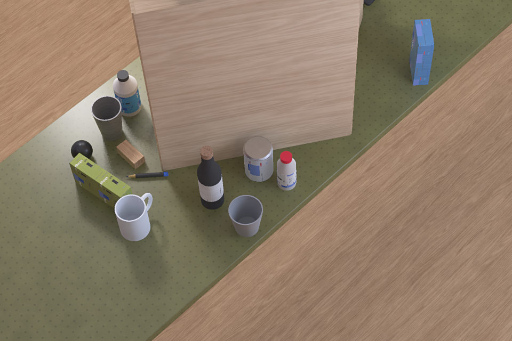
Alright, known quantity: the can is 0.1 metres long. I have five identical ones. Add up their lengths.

It works out to 0.5 metres.

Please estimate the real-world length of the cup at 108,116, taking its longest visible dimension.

Along its longest axis, the cup at 108,116 measures 0.1 metres.

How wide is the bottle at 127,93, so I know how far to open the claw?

The width across the bottle at 127,93 works out to 0.05 metres.

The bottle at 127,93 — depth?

Measured from the camera, the bottle at 127,93 is 2.5 metres away.

